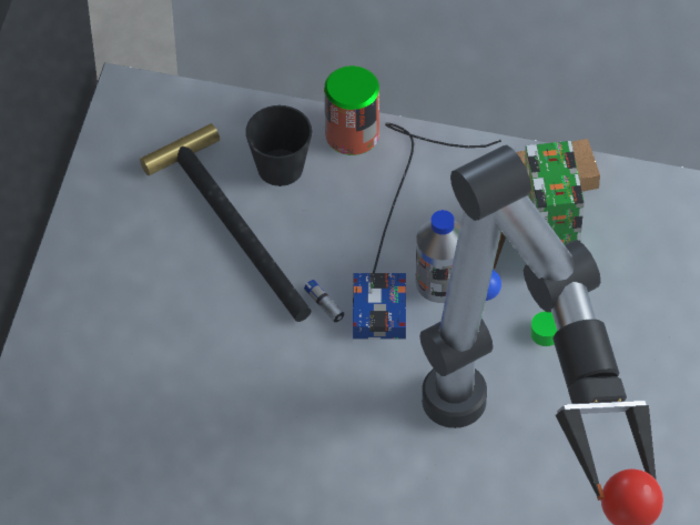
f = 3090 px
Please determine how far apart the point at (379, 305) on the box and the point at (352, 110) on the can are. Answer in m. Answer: Close to 0.28 metres.
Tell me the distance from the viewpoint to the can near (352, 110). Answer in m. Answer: Depth: 4.1 metres.
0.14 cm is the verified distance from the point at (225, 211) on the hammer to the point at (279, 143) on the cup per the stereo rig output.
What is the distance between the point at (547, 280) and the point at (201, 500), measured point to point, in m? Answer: Approximately 0.57 metres.
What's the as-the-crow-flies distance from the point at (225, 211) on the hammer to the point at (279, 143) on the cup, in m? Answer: It looks closer to 0.14 metres, so I'd double-check that 0.14 cm.
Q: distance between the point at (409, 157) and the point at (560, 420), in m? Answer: 0.72 metres
